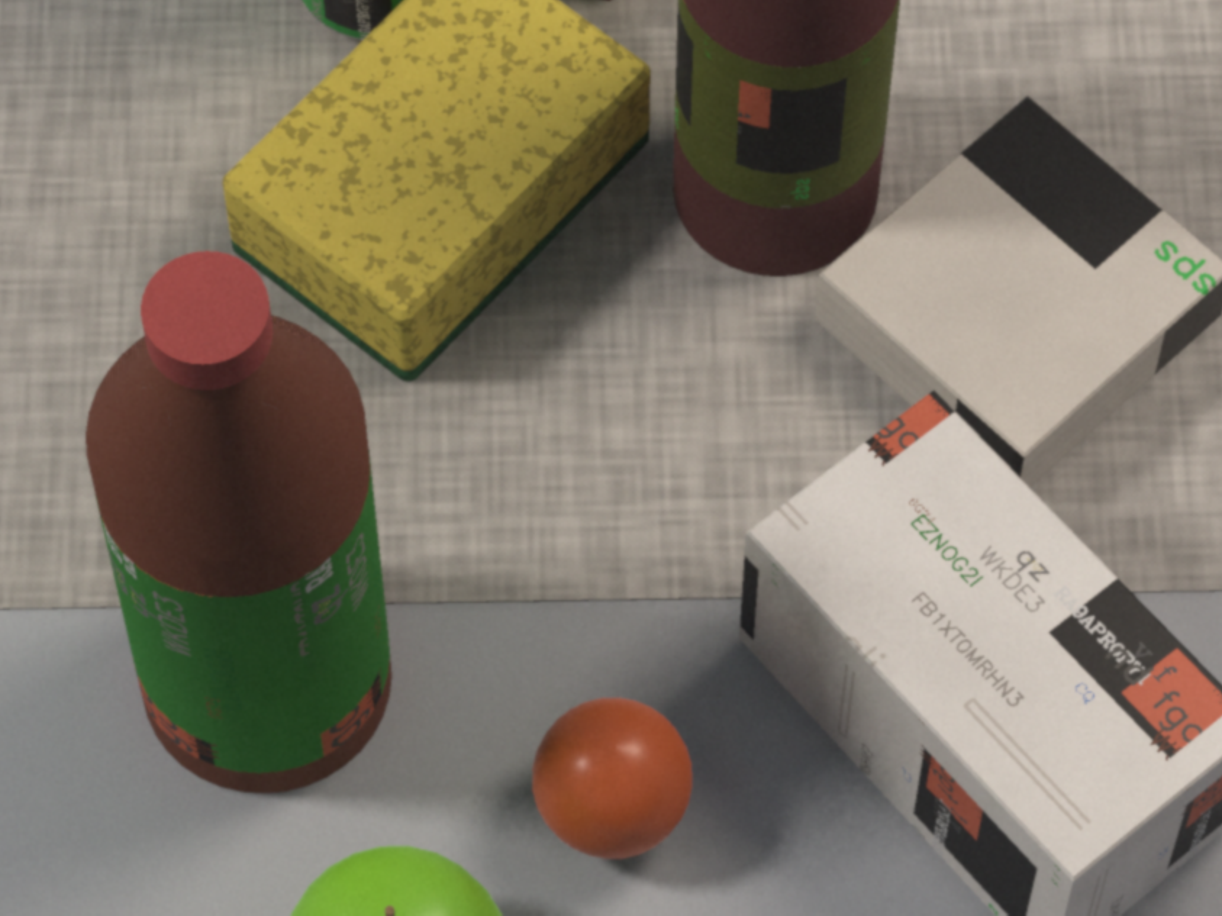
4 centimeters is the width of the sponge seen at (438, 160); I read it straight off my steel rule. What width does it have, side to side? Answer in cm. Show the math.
Actual size = 4.0 cm (given)
There's nothing to calculate: the width is 4.0 cm.
